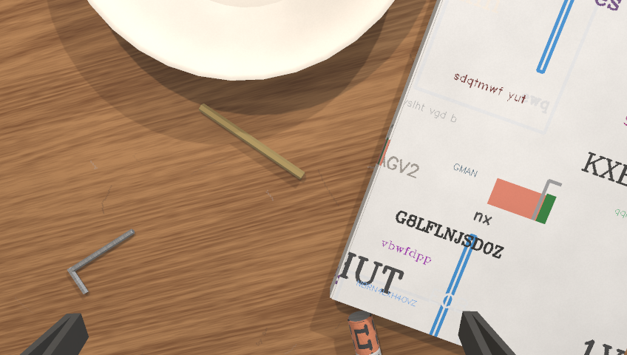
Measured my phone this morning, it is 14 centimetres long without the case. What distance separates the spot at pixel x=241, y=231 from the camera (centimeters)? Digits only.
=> 24.2
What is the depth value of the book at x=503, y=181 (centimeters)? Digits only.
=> 21.6
